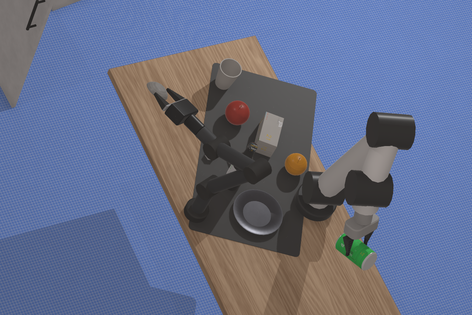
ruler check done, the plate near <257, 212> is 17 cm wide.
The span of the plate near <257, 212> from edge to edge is 17 cm.
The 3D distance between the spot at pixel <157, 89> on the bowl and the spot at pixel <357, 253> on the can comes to 80 cm.
